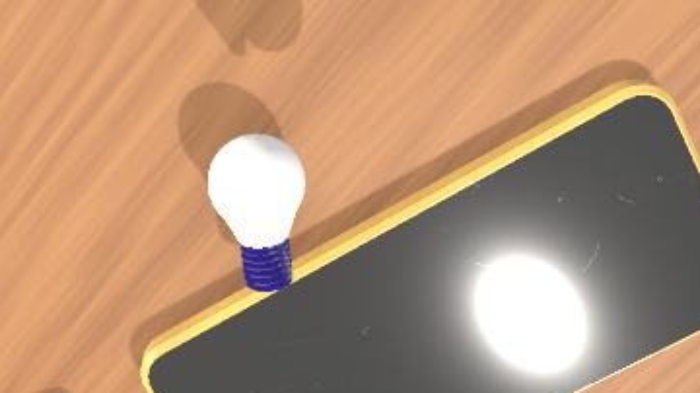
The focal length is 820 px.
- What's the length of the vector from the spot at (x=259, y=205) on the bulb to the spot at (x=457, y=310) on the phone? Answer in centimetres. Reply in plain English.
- It comes to 6.3 centimetres.
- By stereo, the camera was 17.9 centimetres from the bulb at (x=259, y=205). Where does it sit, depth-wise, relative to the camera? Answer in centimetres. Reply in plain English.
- The depth is 17.9 centimetres.
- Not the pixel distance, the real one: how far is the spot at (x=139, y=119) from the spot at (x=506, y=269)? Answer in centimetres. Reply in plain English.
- 9.7 centimetres
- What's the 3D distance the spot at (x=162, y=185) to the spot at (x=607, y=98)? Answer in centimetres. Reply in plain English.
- It comes to 10.6 centimetres.
